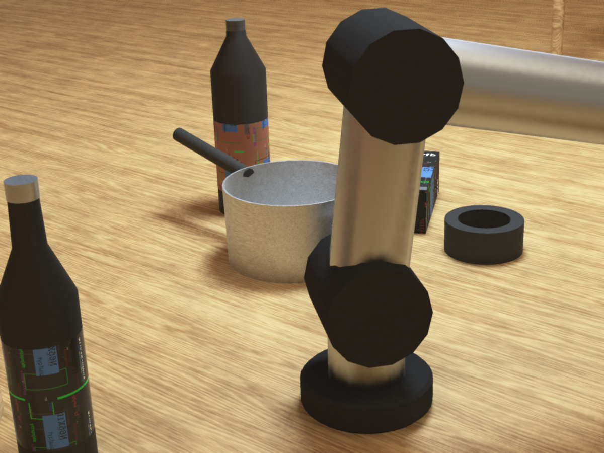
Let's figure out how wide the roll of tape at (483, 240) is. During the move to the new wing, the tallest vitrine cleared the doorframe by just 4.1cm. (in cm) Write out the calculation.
Depth ≈ 145.9 cm
Endpoints: (444, 233), (523, 236)
Span in the image = √((523 - 444)² + (236 - 233)²) = 79 px
Focal length ≈ 1020 px
Actual span = depth · span in the image / focal length = 145.9 · 79 / 1020 = 11.3 cm
